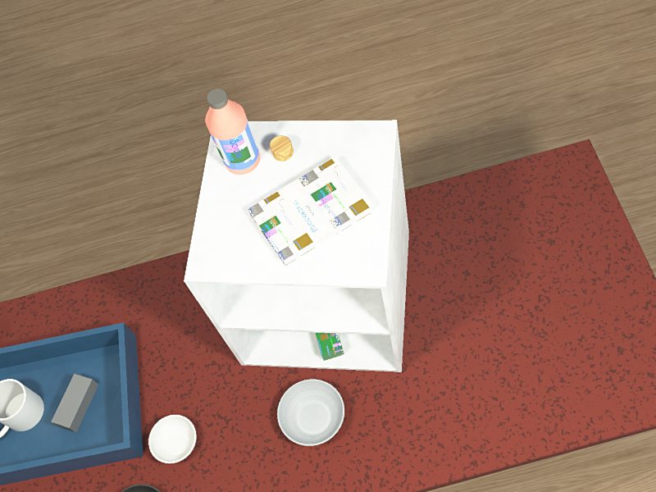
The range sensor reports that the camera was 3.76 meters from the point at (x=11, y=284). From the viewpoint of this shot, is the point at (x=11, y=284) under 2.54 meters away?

Nope.

